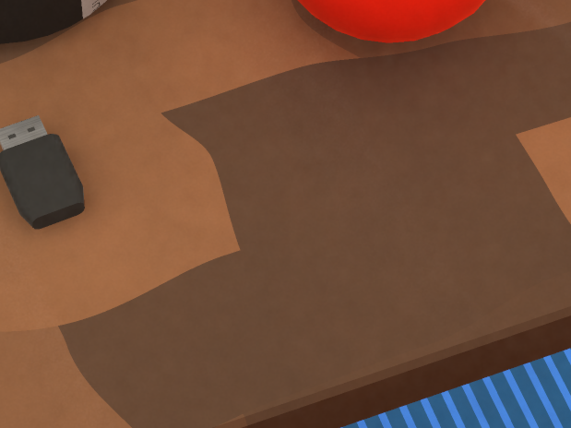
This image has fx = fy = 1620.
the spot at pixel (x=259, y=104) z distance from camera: 509 mm
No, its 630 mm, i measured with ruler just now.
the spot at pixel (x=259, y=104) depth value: 630 mm
